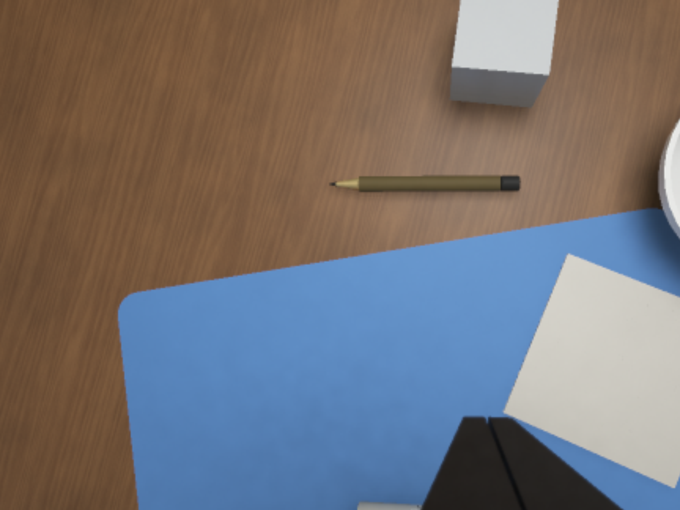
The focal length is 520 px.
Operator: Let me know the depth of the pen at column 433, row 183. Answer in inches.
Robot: 12.2 inches
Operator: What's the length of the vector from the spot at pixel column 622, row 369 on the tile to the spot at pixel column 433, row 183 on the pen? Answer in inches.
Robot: 6 inches
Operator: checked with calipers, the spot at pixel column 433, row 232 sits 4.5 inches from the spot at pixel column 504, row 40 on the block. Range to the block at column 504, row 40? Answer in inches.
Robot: 10.5 inches
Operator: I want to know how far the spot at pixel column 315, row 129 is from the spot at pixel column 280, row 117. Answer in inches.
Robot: 1 inch
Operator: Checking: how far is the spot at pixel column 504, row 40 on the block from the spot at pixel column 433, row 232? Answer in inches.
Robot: 4.5 inches
